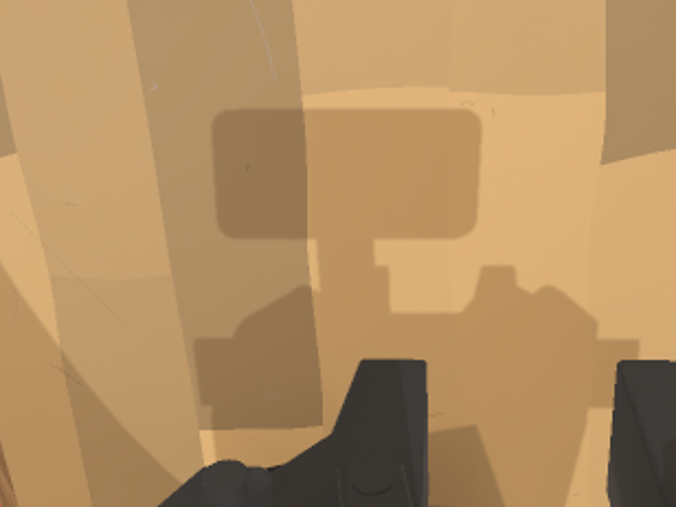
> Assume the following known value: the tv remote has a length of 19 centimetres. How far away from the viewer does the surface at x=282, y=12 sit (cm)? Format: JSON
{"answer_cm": 20.9}
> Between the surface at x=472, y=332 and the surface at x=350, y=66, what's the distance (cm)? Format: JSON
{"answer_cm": 8.9}
